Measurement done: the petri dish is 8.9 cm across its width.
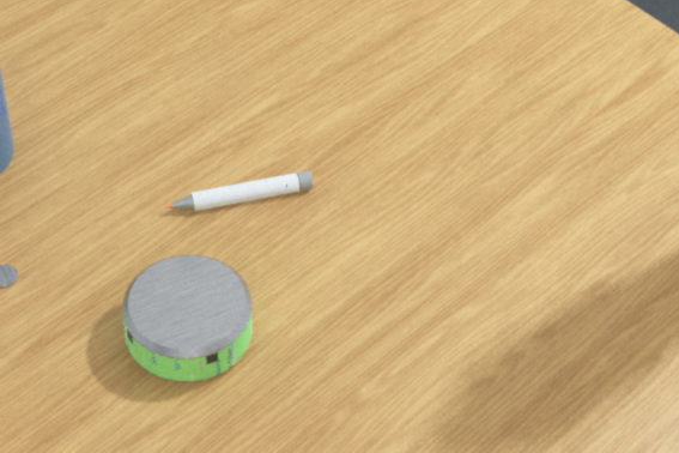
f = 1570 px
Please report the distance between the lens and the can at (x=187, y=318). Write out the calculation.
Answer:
True span ≈ 8.3 cm
Endpoints: (123, 318), (252, 318)
Apparent span = 252 - 123 = 129 px
Distance from the camera = focal length × true span / apparent span = 1570 × 8.3 / 129 = 101.0 cm
